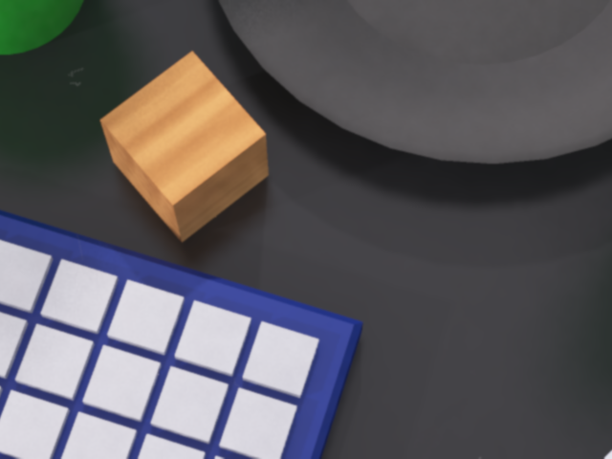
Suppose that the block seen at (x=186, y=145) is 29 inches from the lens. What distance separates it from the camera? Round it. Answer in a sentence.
Relative to the camera, the block seen at (x=186, y=145) sits at a depth of 29 inches.

